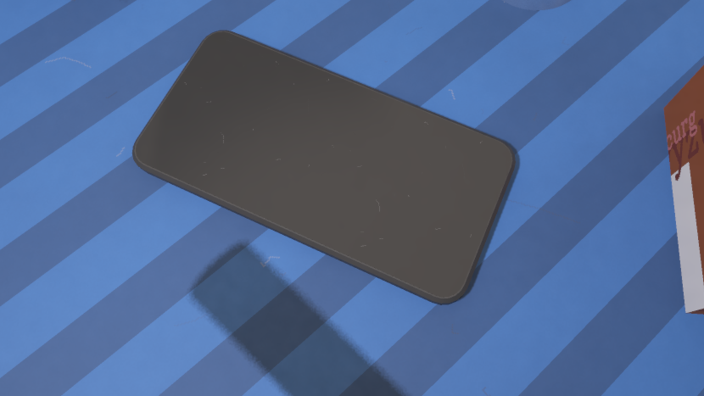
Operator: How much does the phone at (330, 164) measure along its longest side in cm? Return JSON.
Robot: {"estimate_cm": 14.3}
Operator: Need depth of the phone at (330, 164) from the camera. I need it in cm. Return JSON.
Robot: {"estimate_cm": 24.4}
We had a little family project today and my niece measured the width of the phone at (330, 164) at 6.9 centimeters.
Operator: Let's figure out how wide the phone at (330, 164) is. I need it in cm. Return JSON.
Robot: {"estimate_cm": 6.9}
